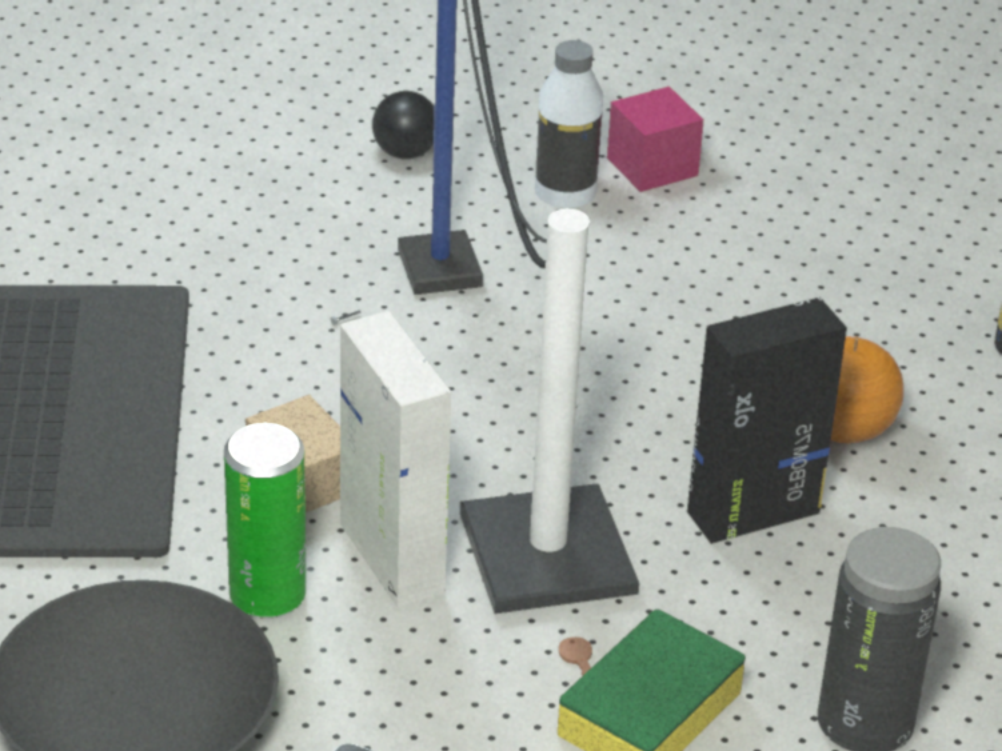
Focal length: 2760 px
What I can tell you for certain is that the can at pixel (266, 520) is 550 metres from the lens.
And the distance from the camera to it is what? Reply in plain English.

It looks closer to 1.81 metres, so I'd double-check that 550 metres.

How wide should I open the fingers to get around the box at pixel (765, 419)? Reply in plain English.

0.1 metres

